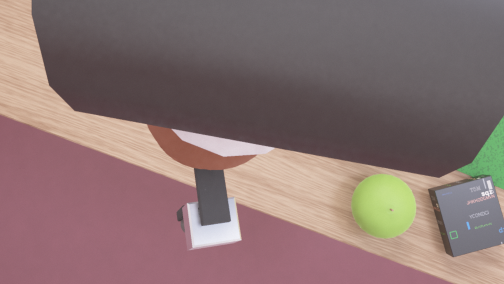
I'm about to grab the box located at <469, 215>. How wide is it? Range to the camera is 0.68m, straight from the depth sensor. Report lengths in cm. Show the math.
Distance from the camera ≈ 68.0 cm, as given
Opposite edges: (438, 224), (499, 206)
Size in the image = sqrt((499 - 438)^2 + (224 - 206)^2) = 64 px
Focal length ≈ 520 px
Actual size = distance from the camera * size in the image / focal length = 68.0 * 64 / 520 = 8.4 cm
